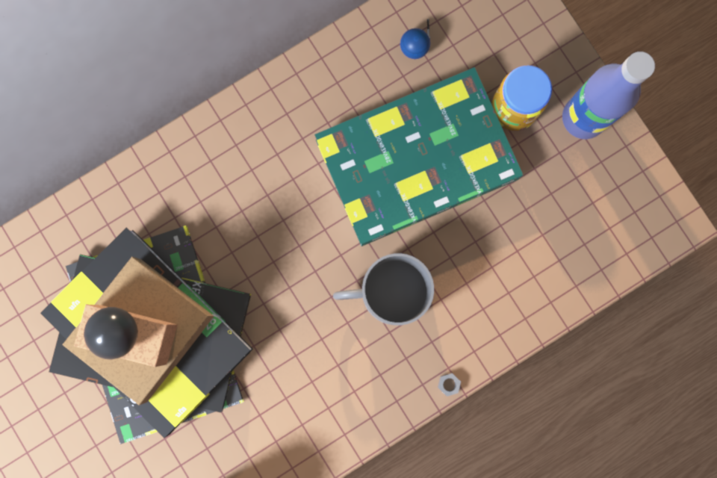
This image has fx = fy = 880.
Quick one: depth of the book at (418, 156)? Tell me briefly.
1.116 m.
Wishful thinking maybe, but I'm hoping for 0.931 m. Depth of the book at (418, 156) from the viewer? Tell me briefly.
Maybe 1.116 m.
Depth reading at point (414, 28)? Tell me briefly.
I'd estimate 1.137 m.
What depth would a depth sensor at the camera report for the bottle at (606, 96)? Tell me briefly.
Roughly 0.996 m.
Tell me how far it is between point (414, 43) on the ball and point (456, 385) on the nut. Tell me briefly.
That's roughly 0.44 m.
